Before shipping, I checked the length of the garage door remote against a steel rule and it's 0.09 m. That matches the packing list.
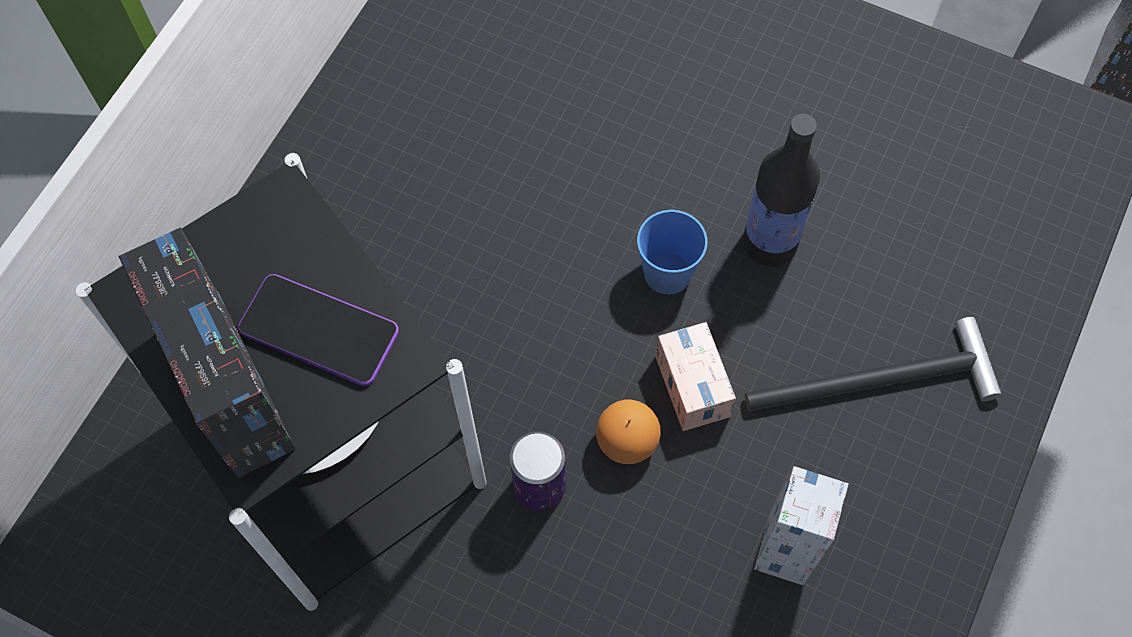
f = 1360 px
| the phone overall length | 0.15 m |
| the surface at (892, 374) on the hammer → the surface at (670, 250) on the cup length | 0.34 m |
